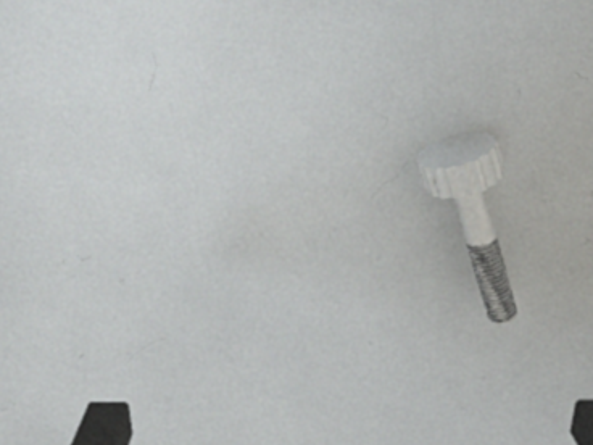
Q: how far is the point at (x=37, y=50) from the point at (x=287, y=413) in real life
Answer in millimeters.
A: I'd say 124 mm.
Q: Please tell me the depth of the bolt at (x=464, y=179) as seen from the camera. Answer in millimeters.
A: Roughly 143 mm.
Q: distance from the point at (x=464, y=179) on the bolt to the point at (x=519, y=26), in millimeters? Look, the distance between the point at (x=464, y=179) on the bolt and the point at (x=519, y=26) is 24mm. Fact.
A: No need to estimate: it's 24 mm.
